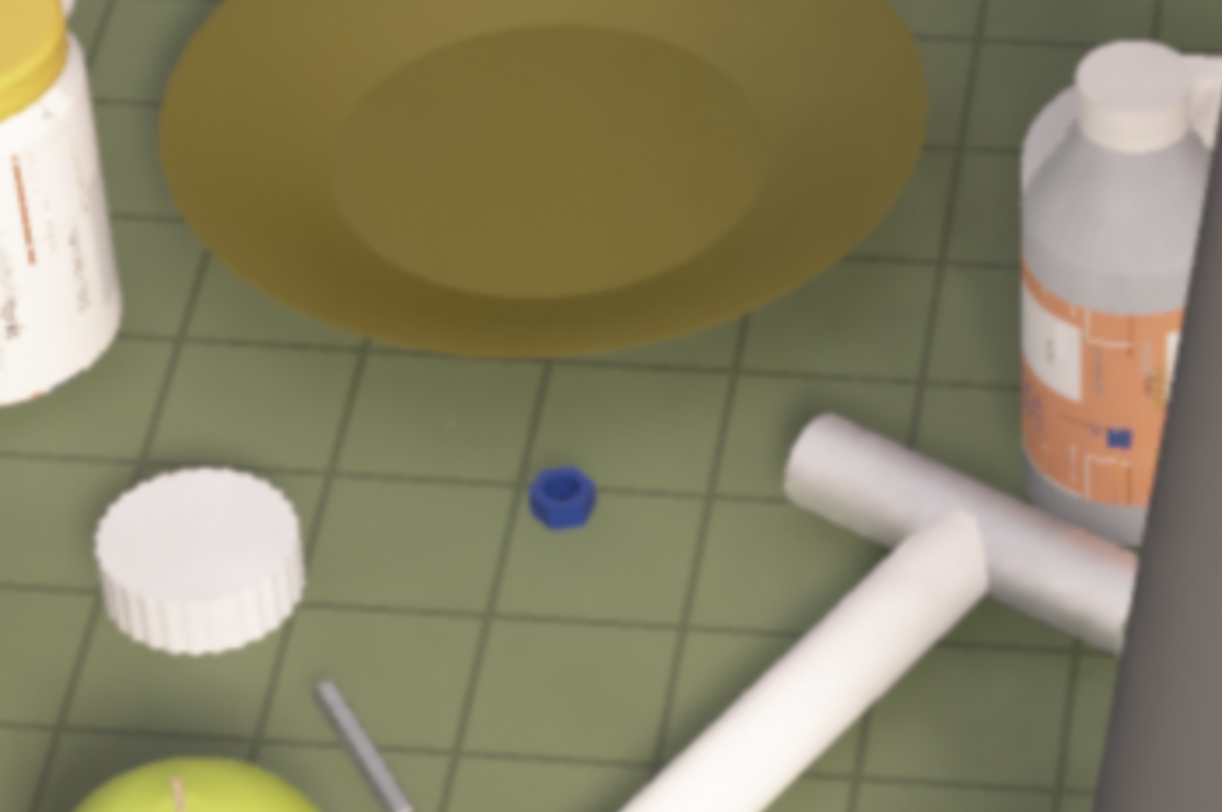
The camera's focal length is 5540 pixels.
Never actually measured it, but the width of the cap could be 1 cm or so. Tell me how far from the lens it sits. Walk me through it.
Physical size ≈ 5.3 cm
Endpoints: (104, 576), (300, 543)
Apparent size = √((300 - 104)² + (576 - 543)²) = 199 px
Depth = focal length × physical size / apparent size = 5540 × 5.3 / 199 = 147.5 cm
